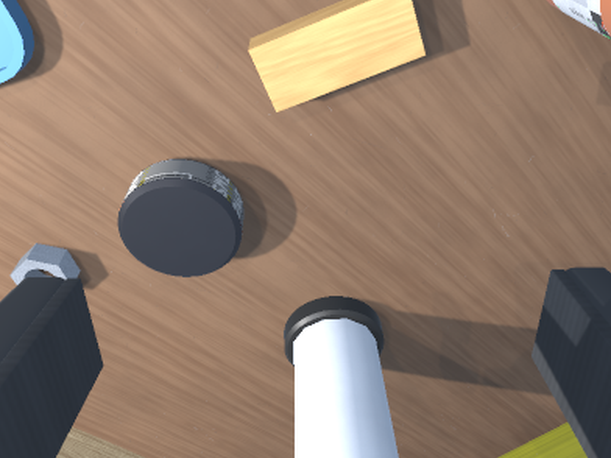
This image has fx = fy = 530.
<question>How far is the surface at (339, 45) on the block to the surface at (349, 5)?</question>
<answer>around 23 mm</answer>
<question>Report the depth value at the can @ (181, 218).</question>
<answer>around 363 mm</answer>
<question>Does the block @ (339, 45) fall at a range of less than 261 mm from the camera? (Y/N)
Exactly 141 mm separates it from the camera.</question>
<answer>Y</answer>
